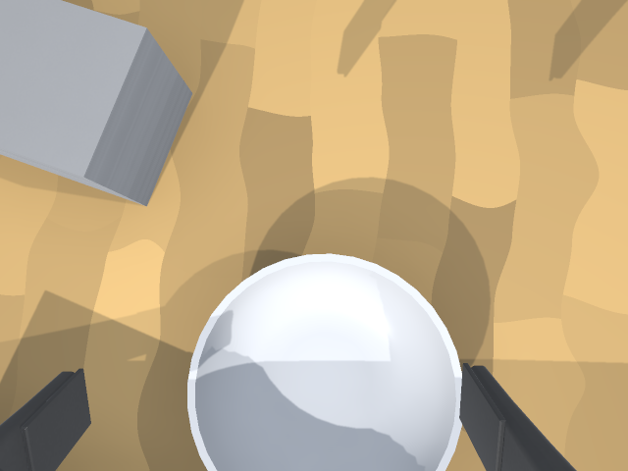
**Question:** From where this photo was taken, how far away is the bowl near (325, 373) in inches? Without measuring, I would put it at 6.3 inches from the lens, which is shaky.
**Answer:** 7.6 inches

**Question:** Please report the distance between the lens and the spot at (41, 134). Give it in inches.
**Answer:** 6.2 inches

